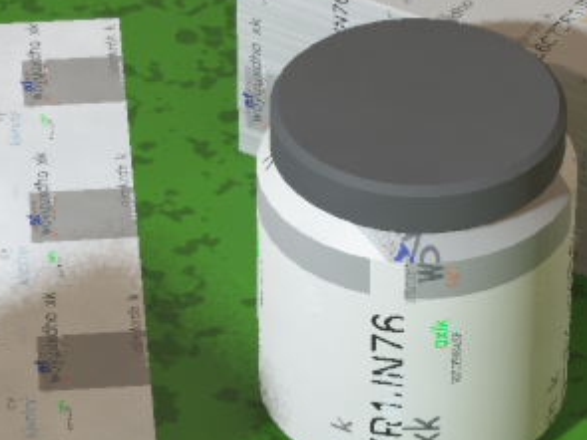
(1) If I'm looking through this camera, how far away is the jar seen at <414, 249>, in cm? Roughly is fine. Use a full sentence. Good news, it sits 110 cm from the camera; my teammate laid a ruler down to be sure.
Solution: Seen from the camera, the jar seen at <414, 249> lies at a depth of 110 cm.
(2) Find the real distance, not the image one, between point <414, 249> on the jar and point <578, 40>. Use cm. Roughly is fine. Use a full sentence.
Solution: The segment joining point <414, 249> on the jar and point <578, 40> has a length of 13 cm.
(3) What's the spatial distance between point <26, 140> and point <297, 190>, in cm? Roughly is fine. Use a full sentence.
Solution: A string stretched from point <26, 140> to point <297, 190> would measure 19 cm.
